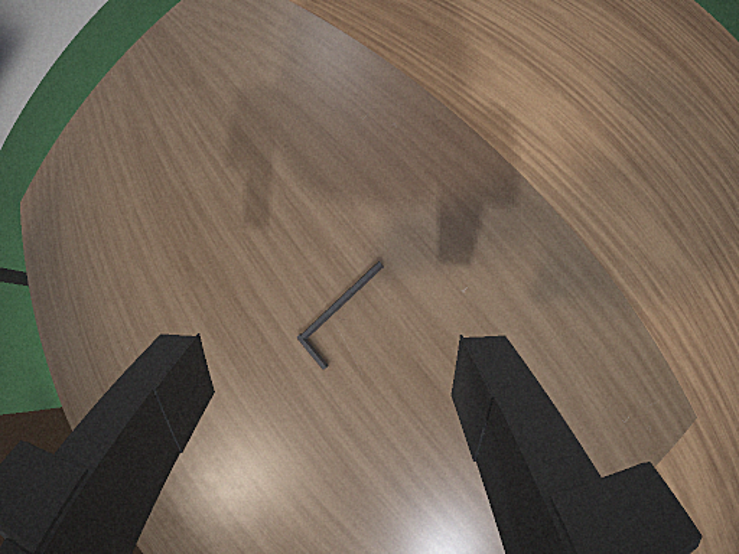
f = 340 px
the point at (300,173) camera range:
160 millimetres.
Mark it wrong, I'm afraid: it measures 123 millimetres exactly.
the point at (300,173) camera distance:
123 millimetres.
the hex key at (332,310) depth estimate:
111 millimetres.
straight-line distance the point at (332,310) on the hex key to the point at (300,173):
53 millimetres.
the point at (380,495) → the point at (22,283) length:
2013 millimetres.
